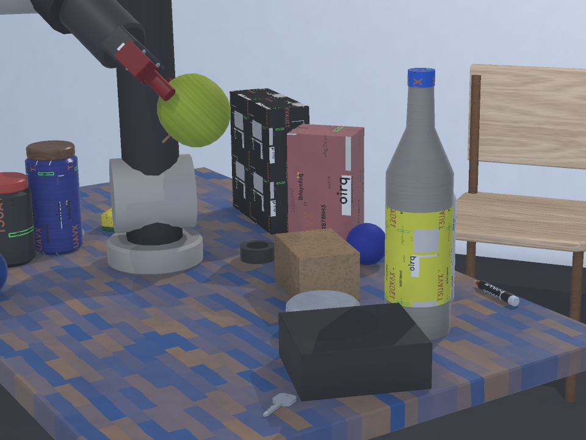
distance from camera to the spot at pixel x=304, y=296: 4.5ft
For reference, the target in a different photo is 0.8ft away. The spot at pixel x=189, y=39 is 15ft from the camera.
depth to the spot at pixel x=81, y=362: 4.1ft
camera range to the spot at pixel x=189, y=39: 15ft
